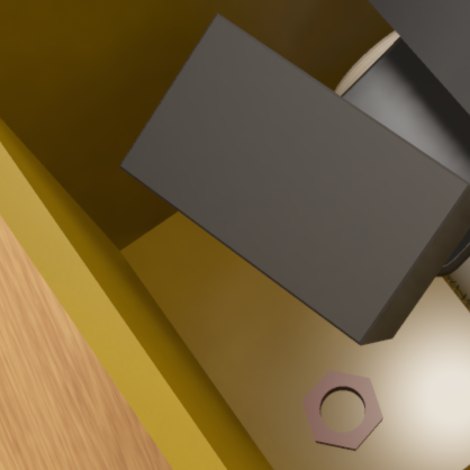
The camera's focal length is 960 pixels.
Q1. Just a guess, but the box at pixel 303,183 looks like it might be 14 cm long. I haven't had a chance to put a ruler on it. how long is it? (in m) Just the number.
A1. 0.101

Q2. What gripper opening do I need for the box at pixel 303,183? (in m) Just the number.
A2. 0.056

